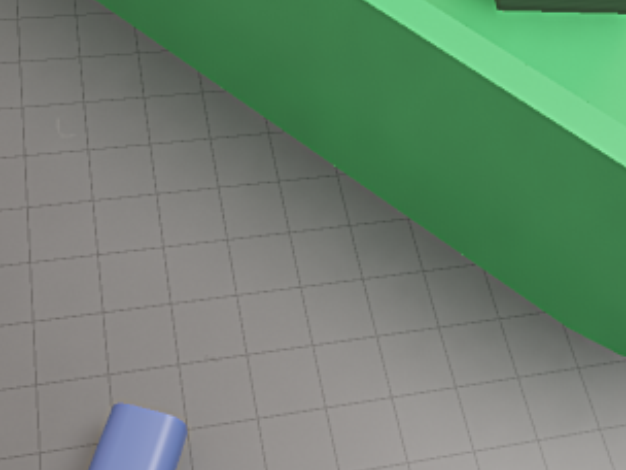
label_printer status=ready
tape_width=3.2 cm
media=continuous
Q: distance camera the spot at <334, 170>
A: 21.9 cm
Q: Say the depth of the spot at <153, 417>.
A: 17.2 cm
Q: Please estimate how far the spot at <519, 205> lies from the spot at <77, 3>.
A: 12.1 cm
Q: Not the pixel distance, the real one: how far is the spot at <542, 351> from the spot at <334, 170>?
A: 6.1 cm
